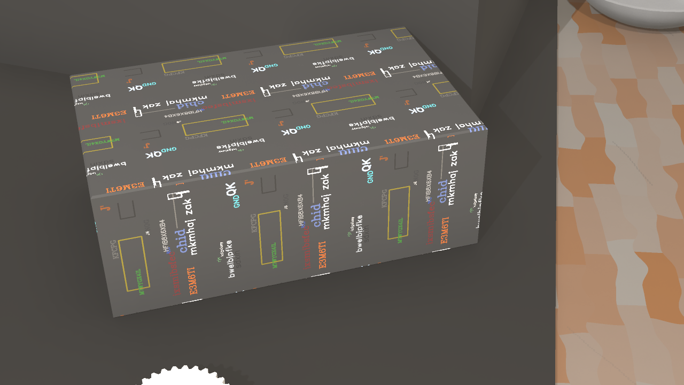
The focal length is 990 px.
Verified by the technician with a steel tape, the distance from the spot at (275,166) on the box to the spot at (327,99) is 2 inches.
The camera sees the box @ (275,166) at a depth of 14 inches.
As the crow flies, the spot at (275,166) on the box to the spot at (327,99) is 2 inches.
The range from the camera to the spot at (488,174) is 18 inches.
